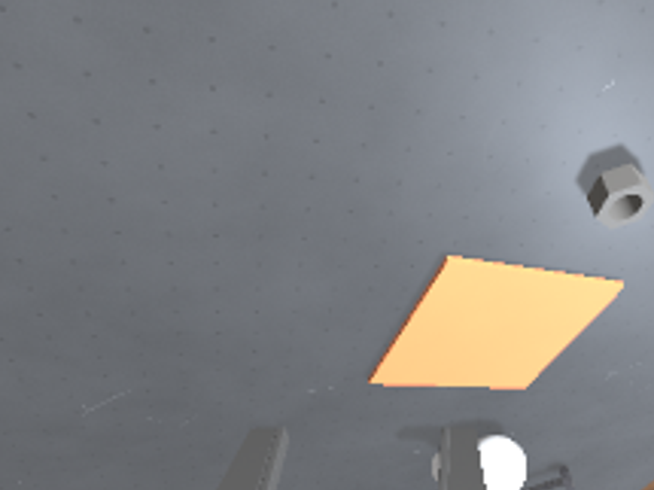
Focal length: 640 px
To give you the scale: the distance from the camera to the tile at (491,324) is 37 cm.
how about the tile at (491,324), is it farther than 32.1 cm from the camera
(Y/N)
Y
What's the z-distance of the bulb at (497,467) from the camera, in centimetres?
46.5 cm
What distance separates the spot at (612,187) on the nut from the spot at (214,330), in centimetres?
21.1 cm
